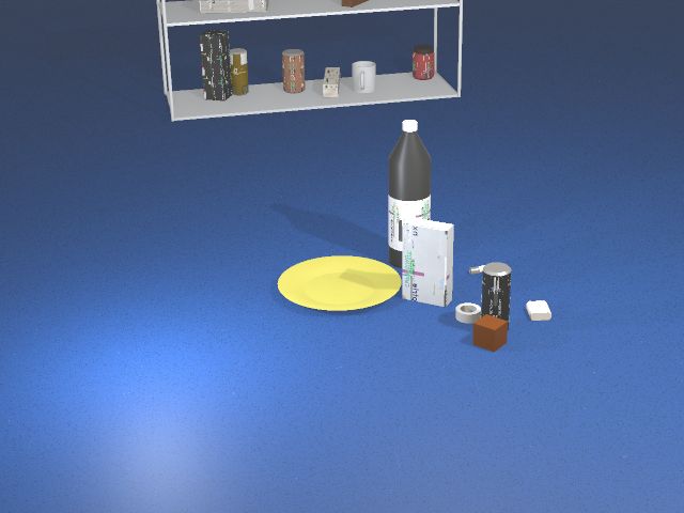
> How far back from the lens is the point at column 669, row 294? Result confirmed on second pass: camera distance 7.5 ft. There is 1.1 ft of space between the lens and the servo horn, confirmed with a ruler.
That's 7.5 ft.
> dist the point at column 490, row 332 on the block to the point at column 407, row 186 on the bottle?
I get 1.3 ft.
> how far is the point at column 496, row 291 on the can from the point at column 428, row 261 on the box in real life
Straight line: 0.6 ft.
